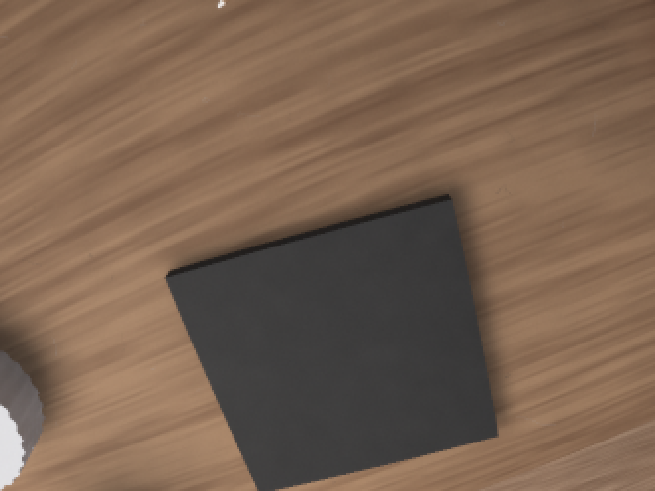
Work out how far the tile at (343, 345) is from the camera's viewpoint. approximately 22.1 cm
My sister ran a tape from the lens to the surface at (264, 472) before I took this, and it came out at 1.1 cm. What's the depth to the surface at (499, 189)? approximately 20.9 cm
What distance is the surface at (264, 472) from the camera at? 1.1 cm can't be right. It looks like about 24 cm.
